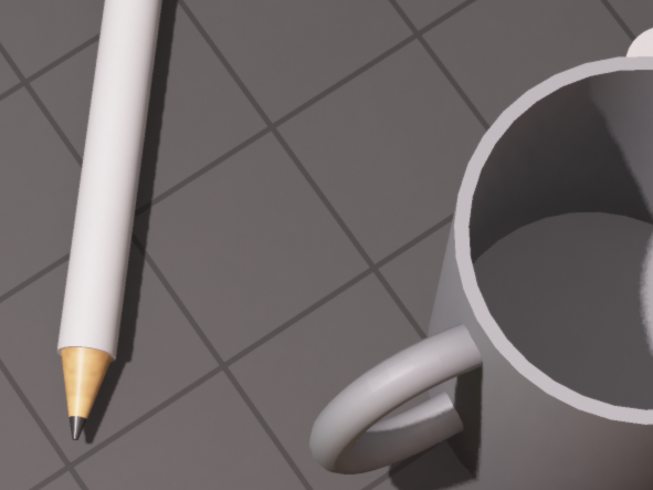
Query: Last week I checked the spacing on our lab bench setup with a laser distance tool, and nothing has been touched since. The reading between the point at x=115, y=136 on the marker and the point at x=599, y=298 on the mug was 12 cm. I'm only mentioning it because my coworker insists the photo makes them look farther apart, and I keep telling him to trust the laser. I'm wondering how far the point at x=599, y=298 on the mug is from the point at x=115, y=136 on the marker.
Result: 12 cm
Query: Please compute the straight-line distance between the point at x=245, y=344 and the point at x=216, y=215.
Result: roughly 3.3 cm
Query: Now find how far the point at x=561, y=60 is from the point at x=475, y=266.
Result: roughly 5.8 cm
